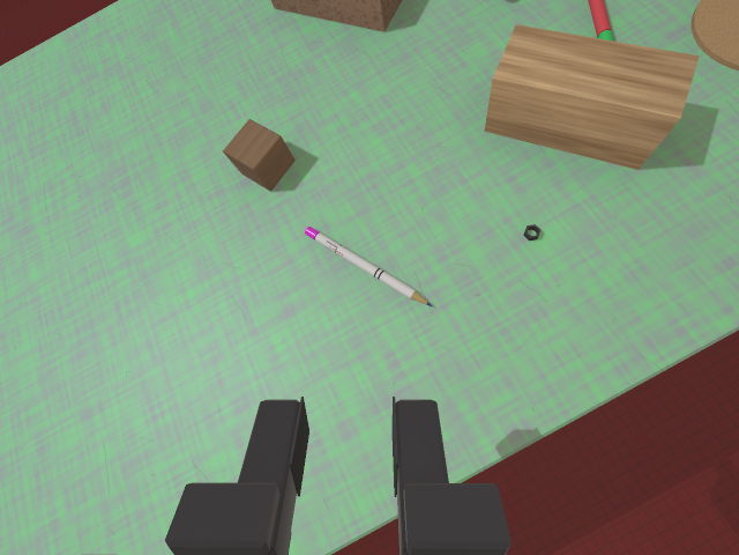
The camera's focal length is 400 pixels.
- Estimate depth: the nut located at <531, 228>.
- 0.283 metres.
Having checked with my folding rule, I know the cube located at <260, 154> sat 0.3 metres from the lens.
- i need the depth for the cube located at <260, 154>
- 0.3 metres.
